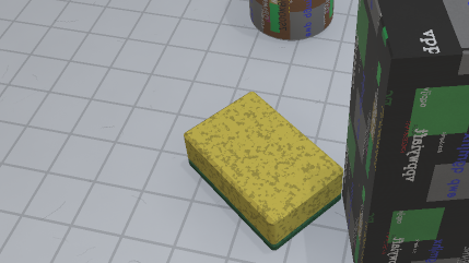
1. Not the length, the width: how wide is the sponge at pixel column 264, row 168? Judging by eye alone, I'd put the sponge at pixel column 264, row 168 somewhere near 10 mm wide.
61 mm
